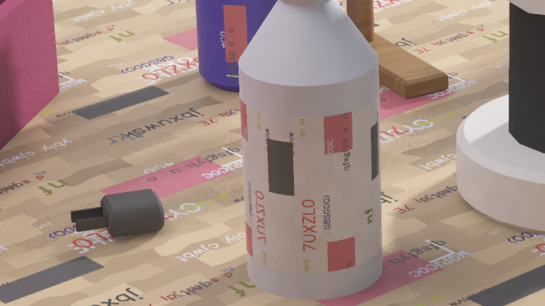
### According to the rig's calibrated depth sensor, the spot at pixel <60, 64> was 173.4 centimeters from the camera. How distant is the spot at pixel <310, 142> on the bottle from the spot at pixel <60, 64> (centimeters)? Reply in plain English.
As the crow flies, the spot at pixel <310, 142> on the bottle to the spot at pixel <60, 64> is 45.8 centimeters.

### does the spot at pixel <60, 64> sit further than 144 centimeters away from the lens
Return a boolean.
true

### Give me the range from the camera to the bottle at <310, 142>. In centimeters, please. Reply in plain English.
Along the camera's viewing axis, the bottle at <310, 142> is 131.8 centimeters out.

